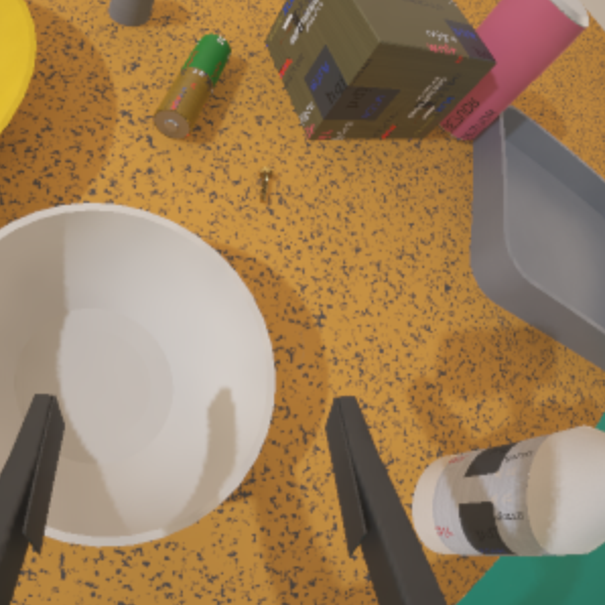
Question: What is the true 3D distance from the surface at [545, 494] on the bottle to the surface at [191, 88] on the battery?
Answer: Just about 24 cm.

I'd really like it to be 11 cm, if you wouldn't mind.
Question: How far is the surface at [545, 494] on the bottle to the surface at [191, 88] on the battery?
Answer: Roughly 24 cm in a straight line.

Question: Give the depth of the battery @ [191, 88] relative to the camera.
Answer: Around 24 cm.

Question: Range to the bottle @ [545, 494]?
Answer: I'd estimate 17 cm.

